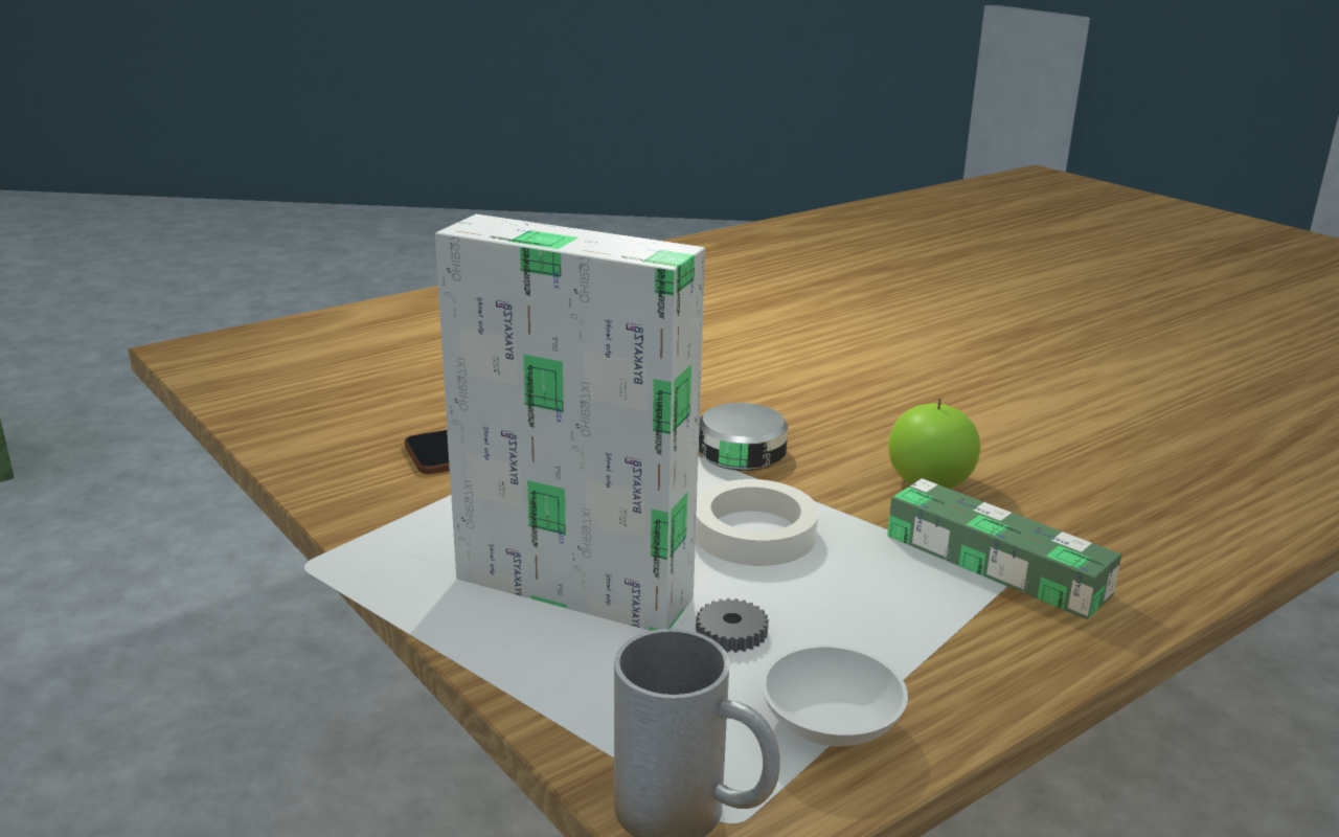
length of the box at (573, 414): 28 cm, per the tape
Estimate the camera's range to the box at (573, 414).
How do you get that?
Real size ≈ 28.0 cm (your figure)
Edges: (558, 605), (570, 228)
Apparent size = √((570 - 558)² + (605 - 228)²) = 377 px
Focal length ≈ 1230 px
Distance = focal length · real size / apparent size = 1230 · 28.0 / 377 = 91.4 cm
